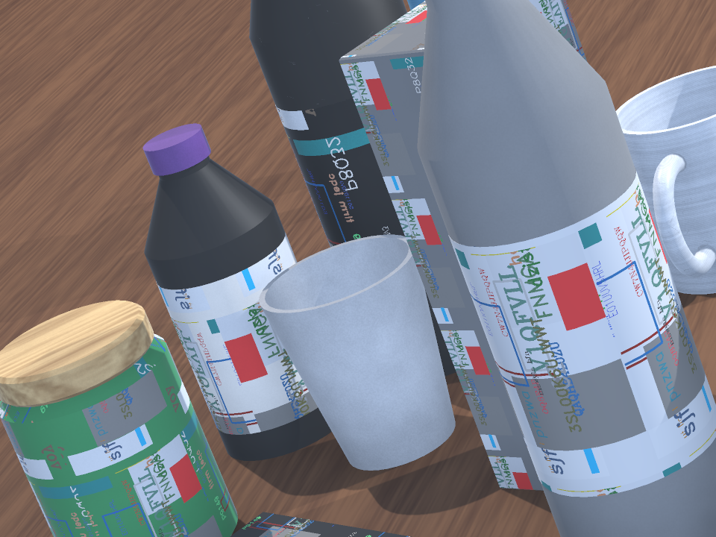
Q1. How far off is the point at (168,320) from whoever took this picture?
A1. approx. 1.464 metres

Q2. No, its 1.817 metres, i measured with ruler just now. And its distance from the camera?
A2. 1.817 metres

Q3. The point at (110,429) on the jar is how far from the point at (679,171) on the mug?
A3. approx. 0.368 metres

